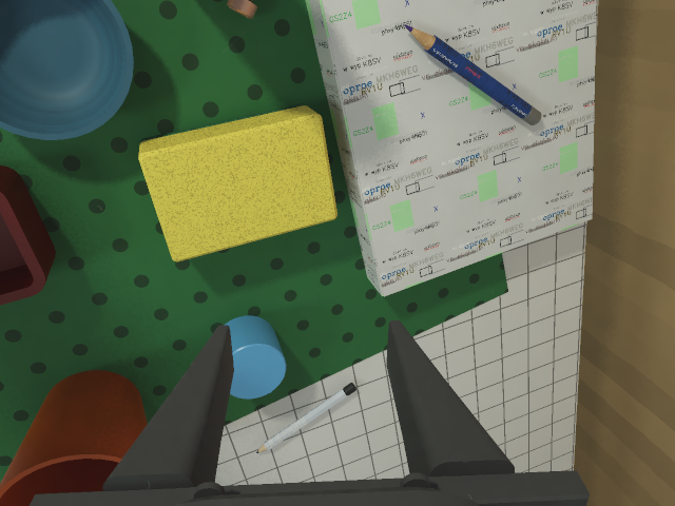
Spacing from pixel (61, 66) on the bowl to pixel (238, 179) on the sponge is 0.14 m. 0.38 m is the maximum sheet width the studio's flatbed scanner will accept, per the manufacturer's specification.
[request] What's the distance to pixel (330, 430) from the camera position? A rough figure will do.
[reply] 0.59 m
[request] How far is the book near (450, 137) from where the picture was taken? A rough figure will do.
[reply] 0.44 m
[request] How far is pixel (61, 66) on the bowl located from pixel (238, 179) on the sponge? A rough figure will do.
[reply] 0.14 m
